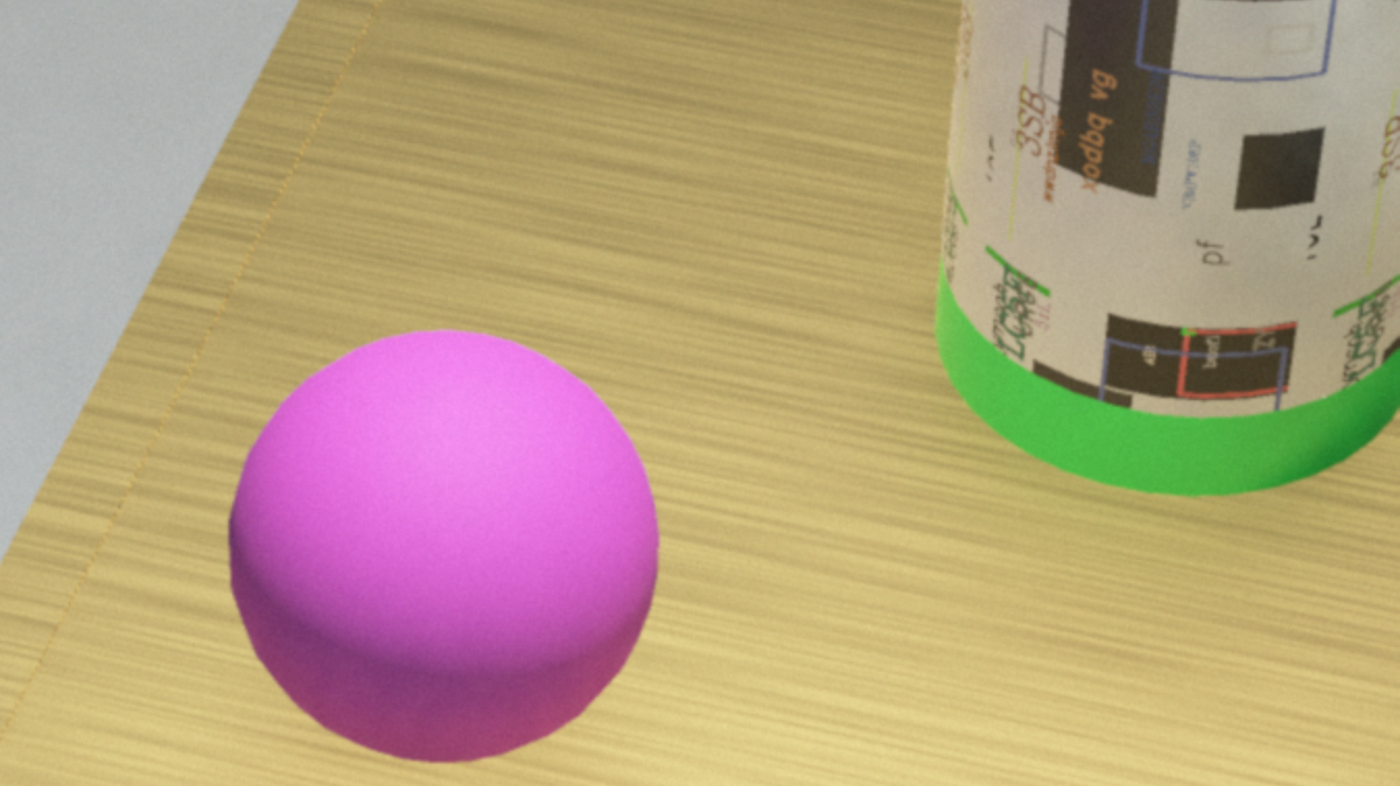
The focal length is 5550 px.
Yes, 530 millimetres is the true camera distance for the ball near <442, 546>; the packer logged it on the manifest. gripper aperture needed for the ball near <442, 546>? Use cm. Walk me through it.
Distance ≈ 53.0 cm (as stated)
Edge pixels: (229, 546), (658, 546)
Size in pixels = 658 − 229 = 429 px
Real size = distance × size in pixels ÷ focal length = 53.0 × 429 ÷ 5550 = 4.1 cm
